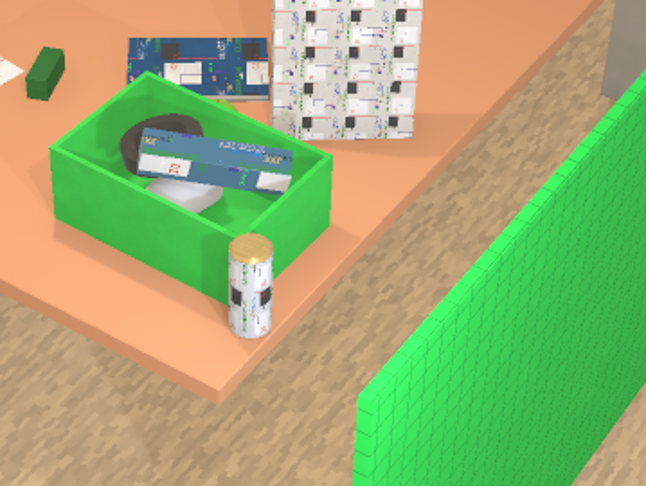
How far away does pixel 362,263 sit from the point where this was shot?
That's 3.42 m.
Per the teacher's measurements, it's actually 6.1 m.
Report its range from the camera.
Depth: 6.1 m.
